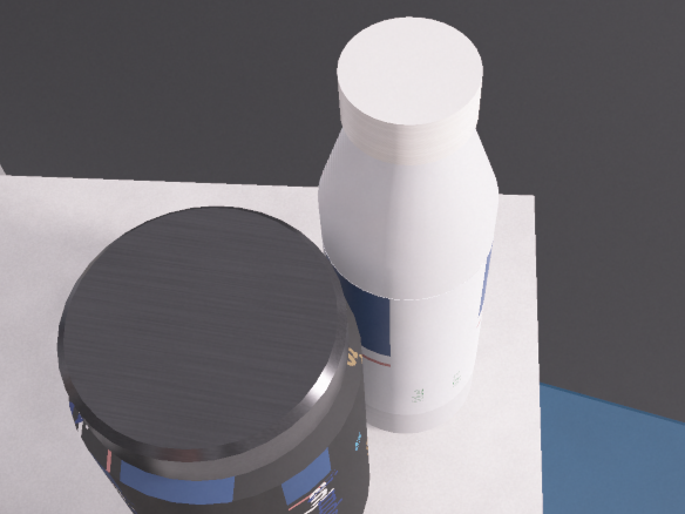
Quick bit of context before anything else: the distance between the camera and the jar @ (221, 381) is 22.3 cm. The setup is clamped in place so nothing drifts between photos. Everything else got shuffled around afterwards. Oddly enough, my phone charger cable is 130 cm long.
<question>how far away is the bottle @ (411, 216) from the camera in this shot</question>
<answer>23.4 cm.</answer>
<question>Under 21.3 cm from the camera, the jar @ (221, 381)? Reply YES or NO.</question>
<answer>NO.</answer>
